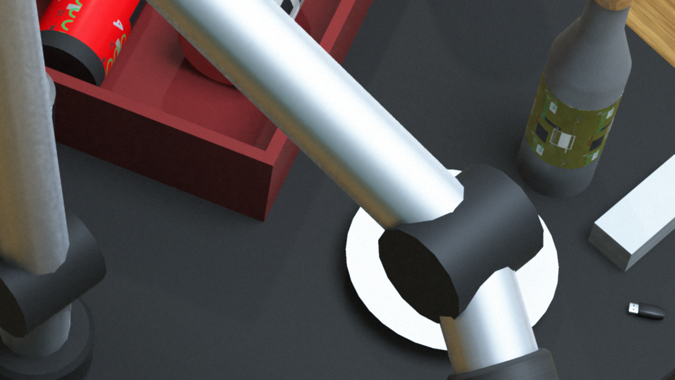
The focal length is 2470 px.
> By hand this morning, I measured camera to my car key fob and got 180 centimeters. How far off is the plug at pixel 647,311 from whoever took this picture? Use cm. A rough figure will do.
183 centimeters
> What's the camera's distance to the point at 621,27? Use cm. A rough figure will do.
174 centimeters
